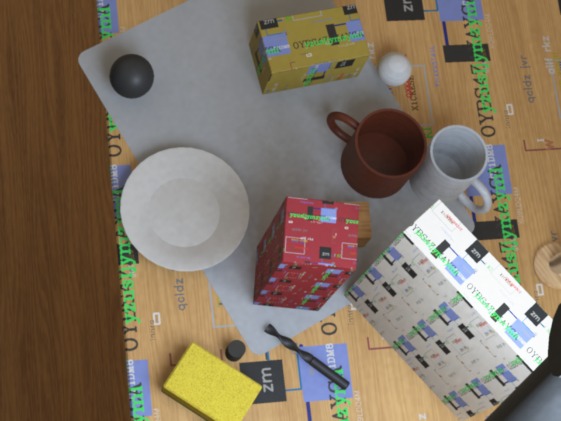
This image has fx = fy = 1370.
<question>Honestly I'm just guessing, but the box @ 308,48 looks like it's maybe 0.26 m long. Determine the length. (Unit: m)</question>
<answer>0.14</answer>
